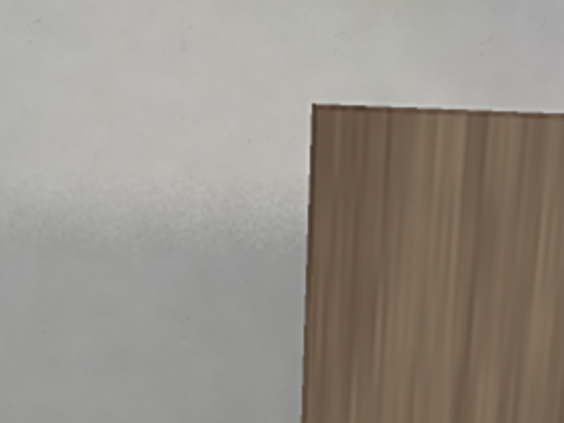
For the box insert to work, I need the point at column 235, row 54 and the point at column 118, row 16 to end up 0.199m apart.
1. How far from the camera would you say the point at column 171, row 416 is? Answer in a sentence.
Its depth is about 0.95m.
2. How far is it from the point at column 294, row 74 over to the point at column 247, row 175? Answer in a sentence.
My estimate is 0.141m.
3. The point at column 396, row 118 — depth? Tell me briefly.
Looks like 0.209m.
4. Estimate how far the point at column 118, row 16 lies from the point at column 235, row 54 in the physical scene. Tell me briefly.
Estimated: 0.149m.
